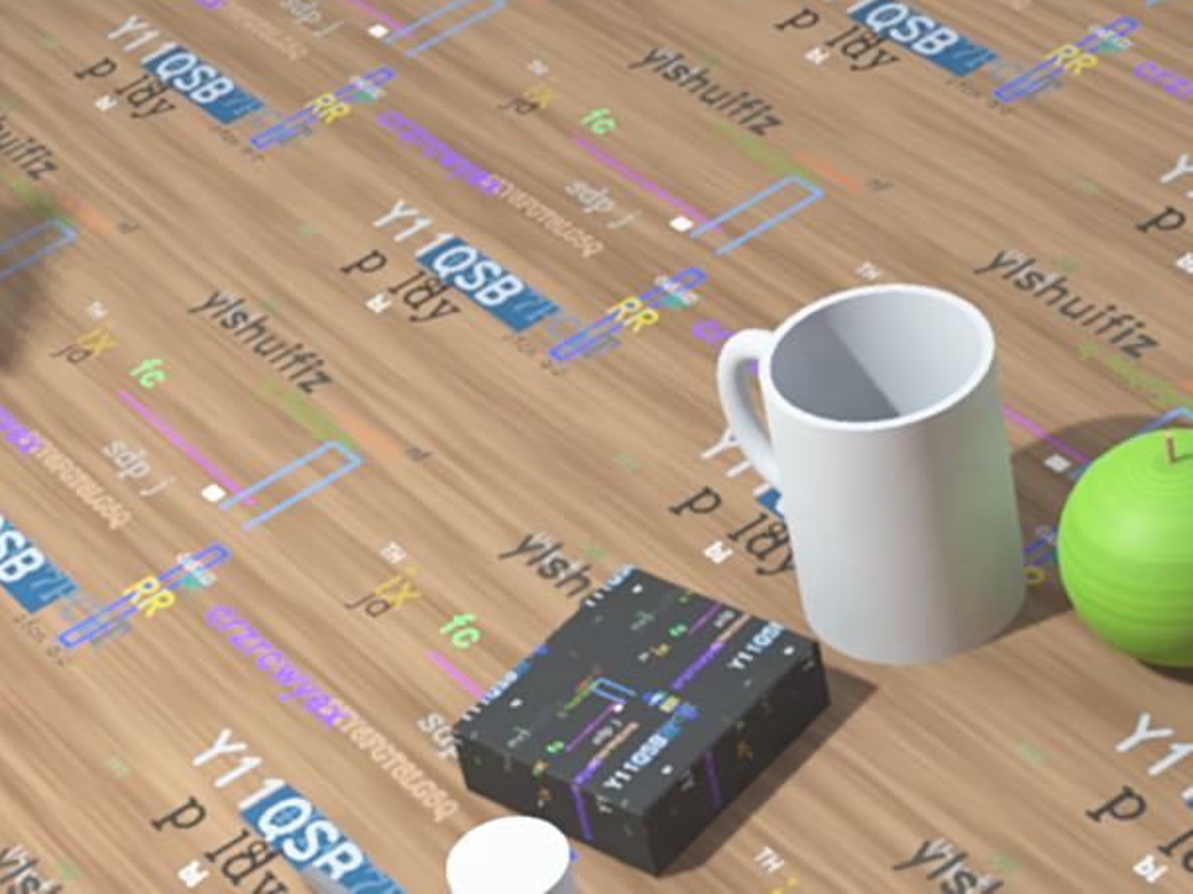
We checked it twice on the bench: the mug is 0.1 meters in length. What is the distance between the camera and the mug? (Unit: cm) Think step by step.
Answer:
Actual size ≈ 10.0 cm (given)
Opposite edges: (846, 294), (898, 662)
Size in pixels = √((898 − 846)² + (662 − 294)²) = 372 px
Focal length ≈ 3850 px
Distance = focal length × actual size ÷ size in pixels = 3850 × 10.0 ÷ 372 = 103.5 cm
